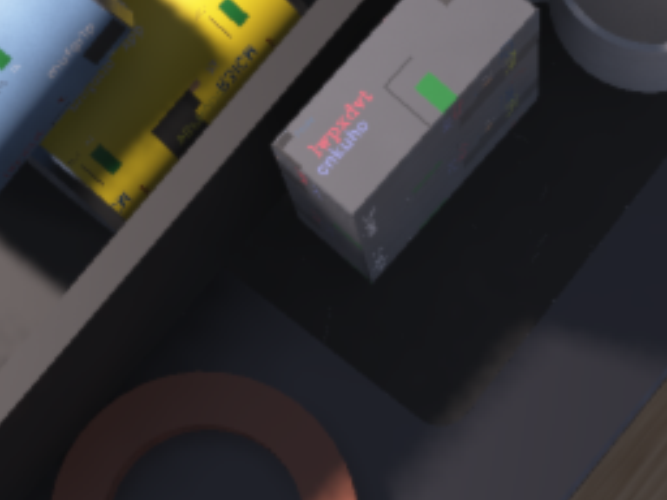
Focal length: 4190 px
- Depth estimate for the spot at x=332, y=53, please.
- 4.8 feet
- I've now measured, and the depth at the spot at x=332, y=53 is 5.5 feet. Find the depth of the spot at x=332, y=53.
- 5.5 feet
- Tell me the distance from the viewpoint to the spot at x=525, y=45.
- 5.5 feet
